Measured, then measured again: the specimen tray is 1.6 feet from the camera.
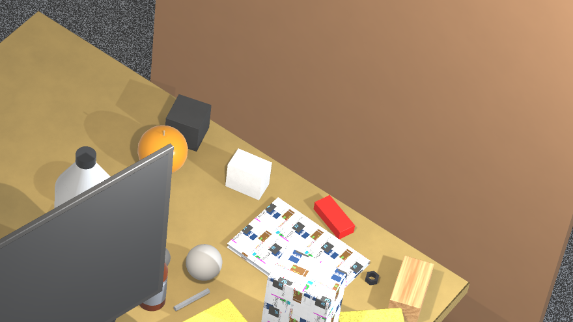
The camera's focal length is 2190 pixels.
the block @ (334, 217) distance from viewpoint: 11.4 feet
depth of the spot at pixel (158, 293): 10.6 feet
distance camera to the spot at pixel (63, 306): 10 feet
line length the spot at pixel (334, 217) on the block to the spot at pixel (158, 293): 1.2 feet
